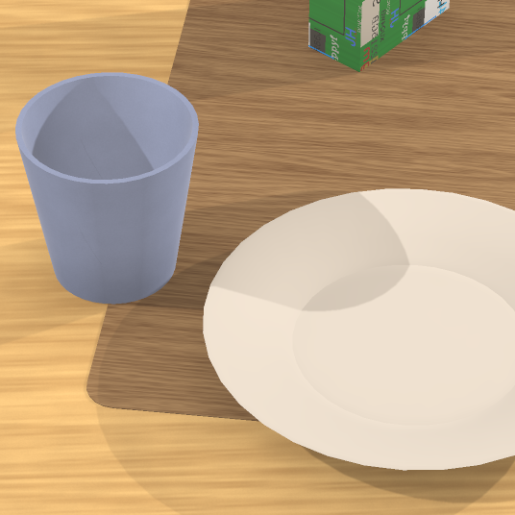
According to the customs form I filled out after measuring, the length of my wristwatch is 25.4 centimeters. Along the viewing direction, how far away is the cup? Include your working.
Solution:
True span ≈ 11.5 cm
Opposite edges: (91, 74), (154, 293)
Span in pixels = √((154 - 91)² + (293 - 74)²) = 228 px
Focal length ≈ 2310 px
Depth = focal length × true span / span in pixels = 2310 × 11.5 / 228 = 116.5 cm
